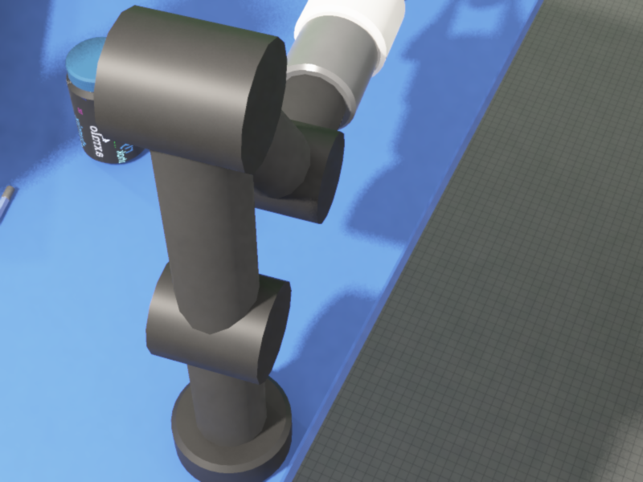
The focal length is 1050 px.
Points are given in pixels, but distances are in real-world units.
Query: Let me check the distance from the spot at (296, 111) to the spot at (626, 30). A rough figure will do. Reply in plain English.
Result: Around 64 inches, point to point.
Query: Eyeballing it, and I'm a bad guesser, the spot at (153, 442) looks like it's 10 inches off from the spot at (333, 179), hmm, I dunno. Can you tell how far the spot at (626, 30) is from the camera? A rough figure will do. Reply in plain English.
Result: The spot at (626, 30) sits about 86 inches away.
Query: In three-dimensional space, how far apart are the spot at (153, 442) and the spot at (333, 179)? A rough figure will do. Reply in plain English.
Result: Looks like 9 inches.
